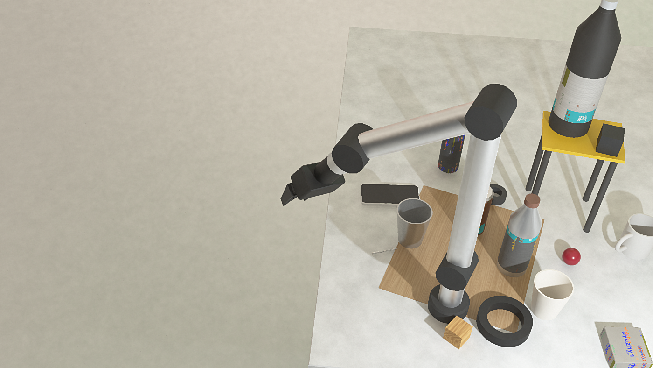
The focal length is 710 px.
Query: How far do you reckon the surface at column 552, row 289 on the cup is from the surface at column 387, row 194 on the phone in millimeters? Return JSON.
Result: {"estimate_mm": 447}
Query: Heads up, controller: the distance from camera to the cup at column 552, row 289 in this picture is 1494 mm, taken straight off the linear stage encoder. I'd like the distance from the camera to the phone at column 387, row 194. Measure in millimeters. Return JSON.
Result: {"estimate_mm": 1727}
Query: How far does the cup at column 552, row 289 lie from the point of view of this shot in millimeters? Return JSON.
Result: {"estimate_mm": 1494}
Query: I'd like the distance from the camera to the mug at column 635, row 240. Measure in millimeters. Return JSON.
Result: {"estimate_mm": 1573}
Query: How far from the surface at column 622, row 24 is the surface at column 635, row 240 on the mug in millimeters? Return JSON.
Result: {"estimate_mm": 2849}
